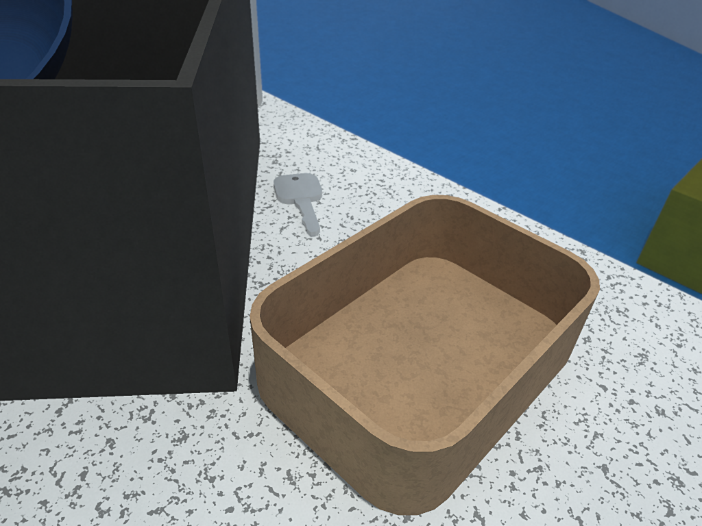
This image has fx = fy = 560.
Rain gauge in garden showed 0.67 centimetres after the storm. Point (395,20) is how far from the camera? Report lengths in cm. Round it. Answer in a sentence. The depth at point (395,20) is 319 centimetres.
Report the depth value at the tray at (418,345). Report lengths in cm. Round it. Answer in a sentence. The distance between the lens and the tray at (418,345) is 23 centimetres.
